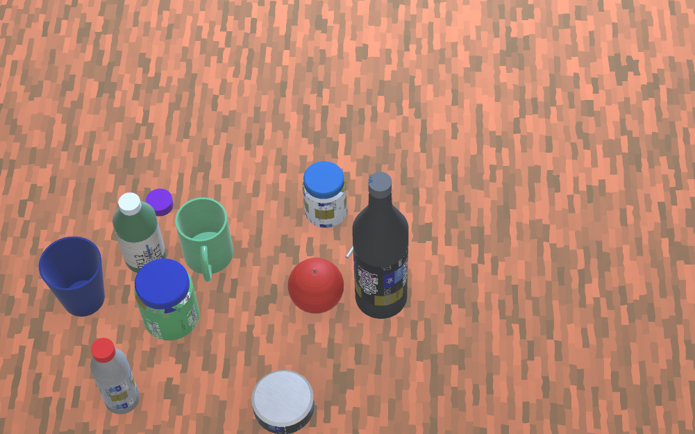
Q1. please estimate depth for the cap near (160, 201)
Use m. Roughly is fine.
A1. 2.1 meters.

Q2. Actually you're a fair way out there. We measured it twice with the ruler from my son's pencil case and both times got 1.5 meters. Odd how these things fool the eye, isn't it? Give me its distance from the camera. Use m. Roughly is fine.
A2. 1.5 meters.

